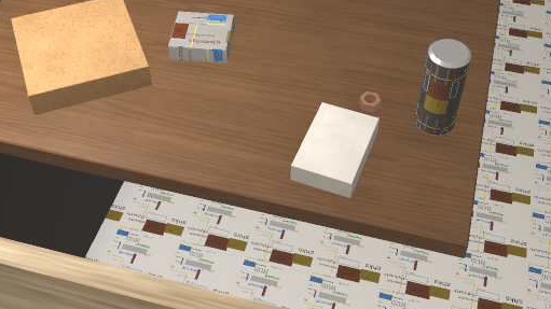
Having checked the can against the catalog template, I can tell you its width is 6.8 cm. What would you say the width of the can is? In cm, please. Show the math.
Physical size = 6.8 cm, as given
There's nothing to calculate: the width is 6.8 cm.
